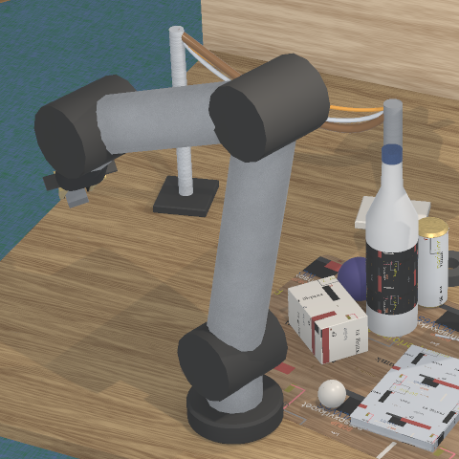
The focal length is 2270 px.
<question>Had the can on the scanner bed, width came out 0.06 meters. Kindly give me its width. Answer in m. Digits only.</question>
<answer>0.06</answer>
